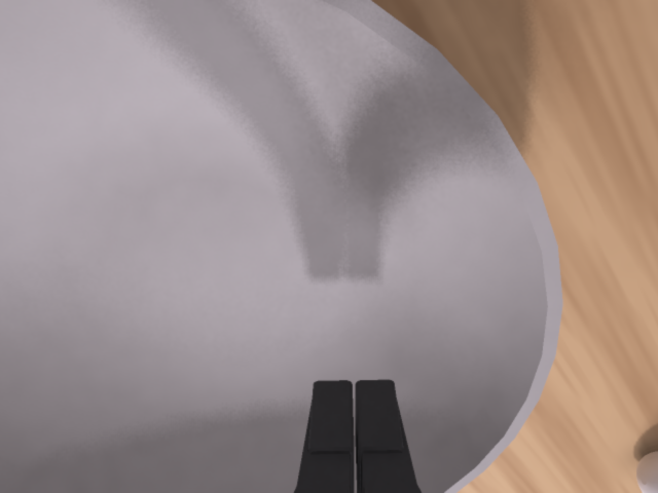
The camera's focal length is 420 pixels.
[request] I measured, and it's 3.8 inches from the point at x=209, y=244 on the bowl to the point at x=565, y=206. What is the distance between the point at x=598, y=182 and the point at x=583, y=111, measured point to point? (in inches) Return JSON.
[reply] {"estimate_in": 0.8}
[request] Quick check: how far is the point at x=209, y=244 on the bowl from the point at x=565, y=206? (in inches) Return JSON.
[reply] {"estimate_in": 3.8}
